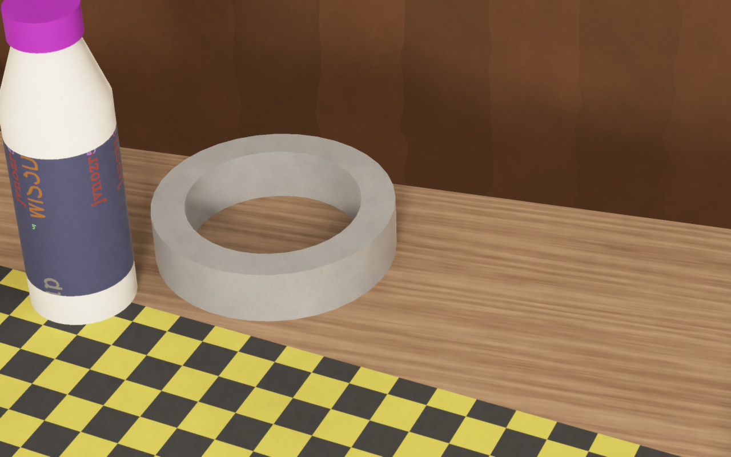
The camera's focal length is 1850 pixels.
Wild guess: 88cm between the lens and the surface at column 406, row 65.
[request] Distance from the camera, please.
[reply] 109cm.
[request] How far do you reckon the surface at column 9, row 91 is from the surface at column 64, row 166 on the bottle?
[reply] 4cm.
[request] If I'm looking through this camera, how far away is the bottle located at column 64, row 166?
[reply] 72cm.
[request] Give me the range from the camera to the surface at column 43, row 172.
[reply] 72cm.
